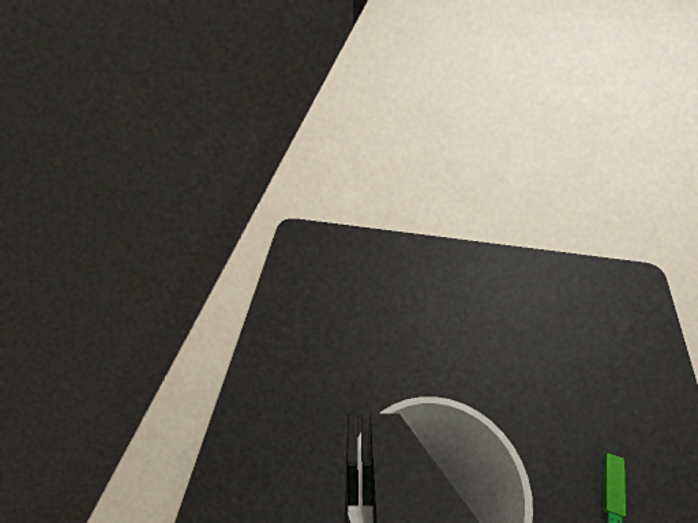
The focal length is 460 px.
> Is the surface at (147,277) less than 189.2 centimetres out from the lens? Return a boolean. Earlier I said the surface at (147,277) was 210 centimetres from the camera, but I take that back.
True.
